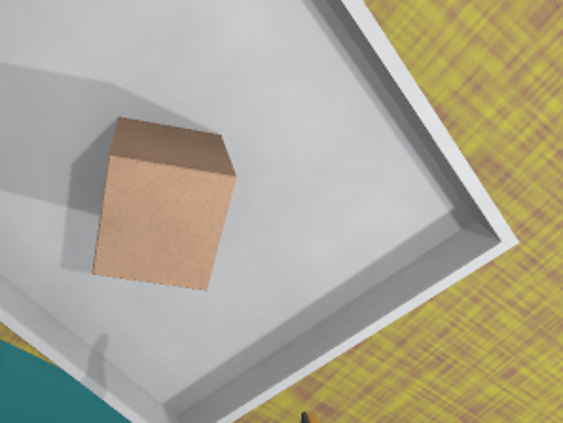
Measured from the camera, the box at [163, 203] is 0.225 meters away.
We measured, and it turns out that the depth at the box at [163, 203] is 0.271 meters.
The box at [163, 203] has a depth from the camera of 0.271 meters.
